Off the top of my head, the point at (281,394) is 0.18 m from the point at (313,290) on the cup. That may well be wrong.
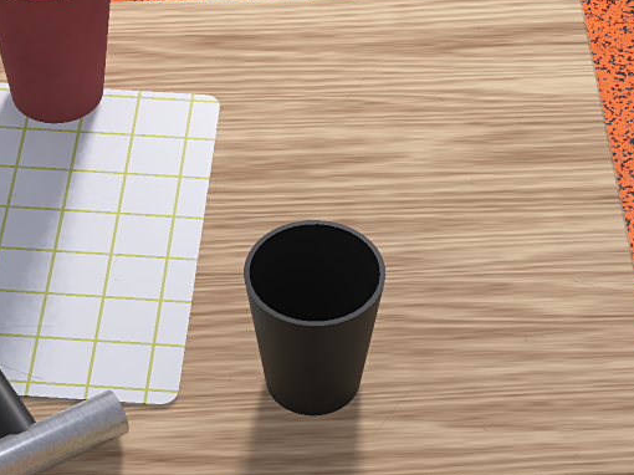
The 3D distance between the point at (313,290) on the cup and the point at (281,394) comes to 0.06 m.
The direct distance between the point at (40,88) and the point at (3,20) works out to 0.06 m.
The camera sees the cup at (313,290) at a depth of 1.38 m.
